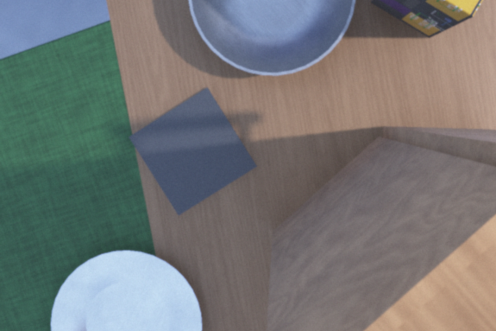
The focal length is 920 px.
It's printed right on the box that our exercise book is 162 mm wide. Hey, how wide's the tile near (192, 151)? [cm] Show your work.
Depth ≈ 98.4 cm
Endpoints: (153, 176), (231, 127)
Size in pixels = √((231 − 153)² + (176 − 127)²) = 92 px
True size = depth × size in pixels ÷ focal length = 98.4 × 92 ÷ 920 = 9.8 cm
